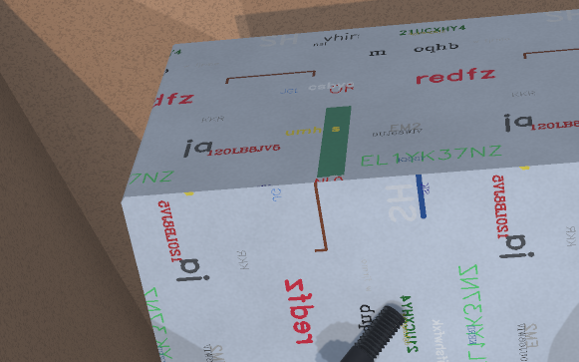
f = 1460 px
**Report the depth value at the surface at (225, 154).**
about 329 millimetres

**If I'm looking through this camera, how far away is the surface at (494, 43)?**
about 353 millimetres

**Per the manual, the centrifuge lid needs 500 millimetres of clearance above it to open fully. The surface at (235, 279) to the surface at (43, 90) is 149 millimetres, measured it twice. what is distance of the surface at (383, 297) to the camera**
about 328 millimetres

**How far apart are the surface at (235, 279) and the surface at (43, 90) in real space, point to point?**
149 millimetres

